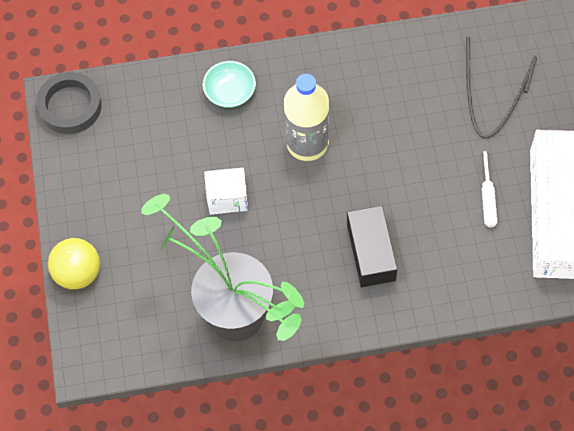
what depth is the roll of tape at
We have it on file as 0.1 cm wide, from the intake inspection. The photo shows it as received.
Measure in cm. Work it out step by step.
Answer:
0.1 cm can't be right, so I'll go by the picture.
True span: about 10.2 cm
Opposite edges: (39, 113), (98, 93)
Apparent span = sqrt((98 - 39)^2 + (113 - 93)^2) = 62 px
Focal length: about 1340 px
Depth = focal length * true span / apparent span = 1340 * 10.2 / 62 = 220.5 cm
